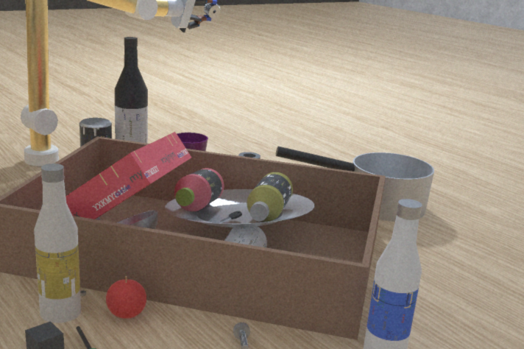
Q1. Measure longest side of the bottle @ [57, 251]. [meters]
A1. It's 0.236 m long.

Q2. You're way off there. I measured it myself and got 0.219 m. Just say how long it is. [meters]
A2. It's 0.219 m long.

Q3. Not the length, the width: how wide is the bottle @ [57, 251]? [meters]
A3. 0.053 m wide.

